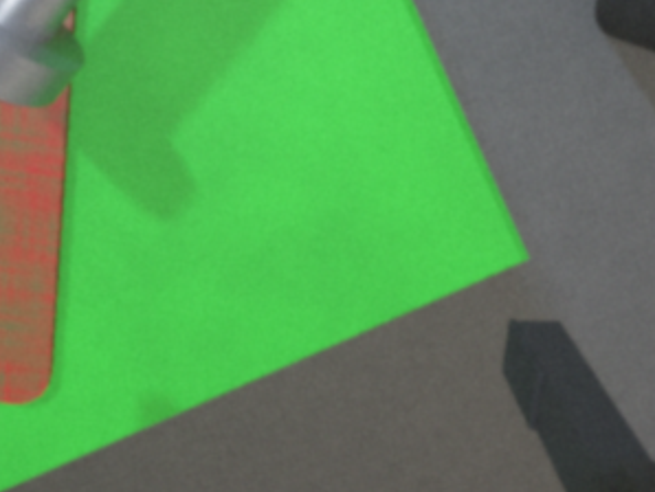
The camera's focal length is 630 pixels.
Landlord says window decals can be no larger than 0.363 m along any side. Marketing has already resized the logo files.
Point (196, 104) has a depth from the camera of 0.135 m.
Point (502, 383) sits 1.126 m from the camera.
